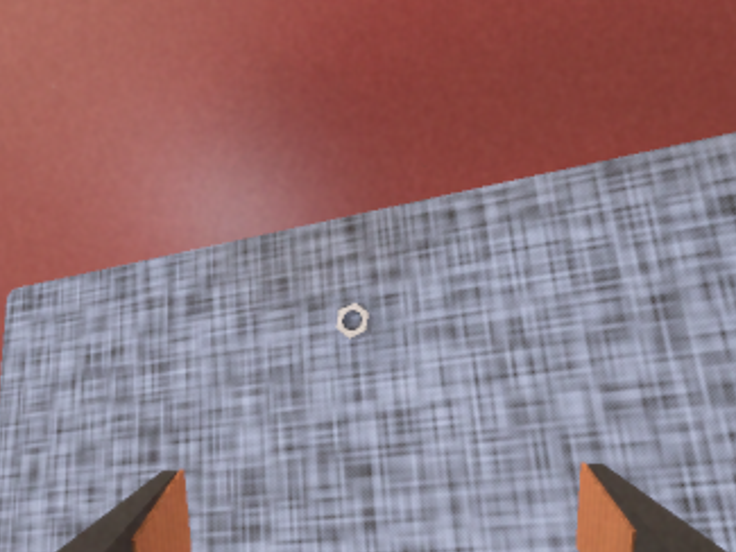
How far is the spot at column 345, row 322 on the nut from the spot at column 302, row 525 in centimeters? 12.4cm
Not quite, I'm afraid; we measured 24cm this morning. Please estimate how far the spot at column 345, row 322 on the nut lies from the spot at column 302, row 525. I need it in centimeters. 24cm
